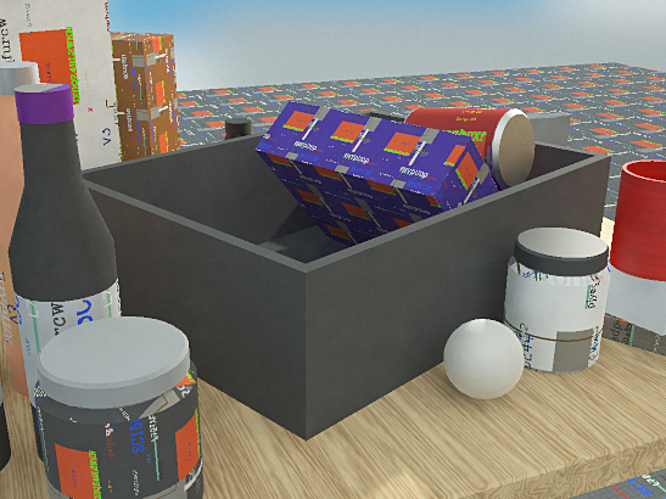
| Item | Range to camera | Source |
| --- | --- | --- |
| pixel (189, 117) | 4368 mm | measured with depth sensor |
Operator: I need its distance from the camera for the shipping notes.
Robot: You said it's 4368 mm.
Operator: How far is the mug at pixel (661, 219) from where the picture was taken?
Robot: The camera is 603 mm from the mug at pixel (661, 219).
